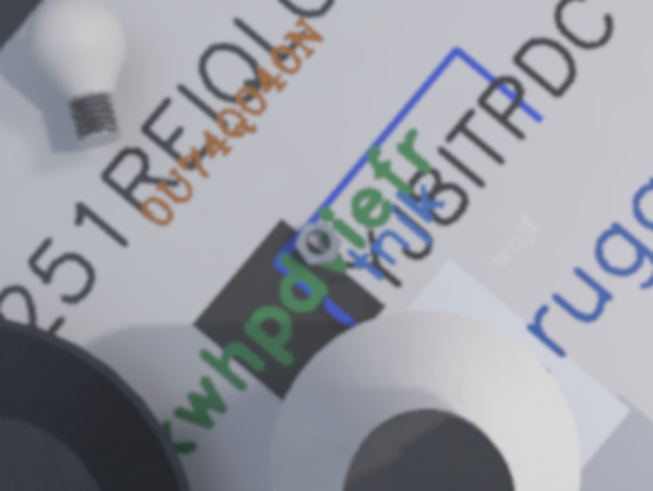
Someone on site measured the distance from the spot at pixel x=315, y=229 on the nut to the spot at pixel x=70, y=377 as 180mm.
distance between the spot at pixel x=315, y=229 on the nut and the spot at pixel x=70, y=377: 180mm
